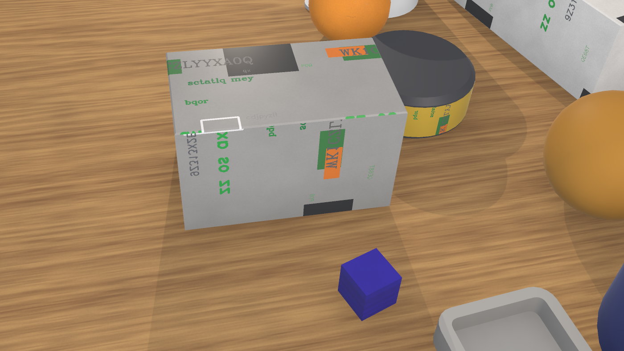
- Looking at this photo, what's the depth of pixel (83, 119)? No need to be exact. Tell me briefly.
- Depth: 47 cm.
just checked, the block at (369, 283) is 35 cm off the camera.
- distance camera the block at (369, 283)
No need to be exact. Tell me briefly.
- From what you told me, 35 cm.
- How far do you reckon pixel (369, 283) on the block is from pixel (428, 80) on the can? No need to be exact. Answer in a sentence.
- It comes to 16 cm.
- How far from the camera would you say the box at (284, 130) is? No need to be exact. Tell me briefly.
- 36 cm.
